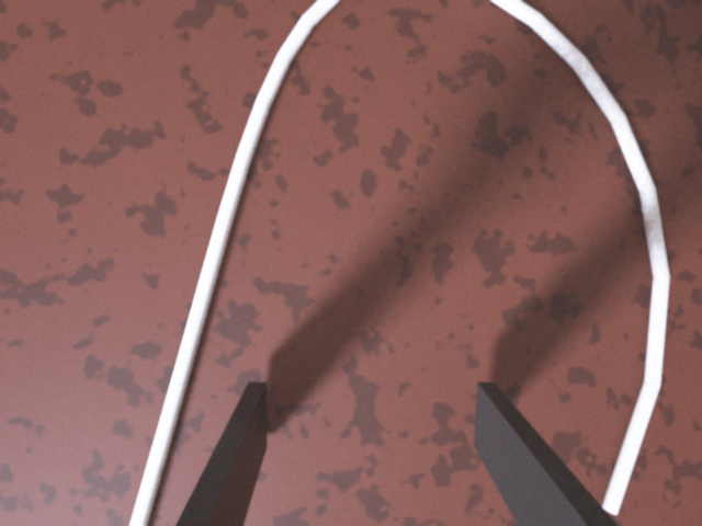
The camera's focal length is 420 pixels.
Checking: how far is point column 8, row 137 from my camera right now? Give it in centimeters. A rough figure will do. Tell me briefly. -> 12 centimeters or so.
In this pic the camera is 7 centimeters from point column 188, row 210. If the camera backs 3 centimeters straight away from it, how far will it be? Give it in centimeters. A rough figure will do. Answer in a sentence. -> That would be 10 centimeters.
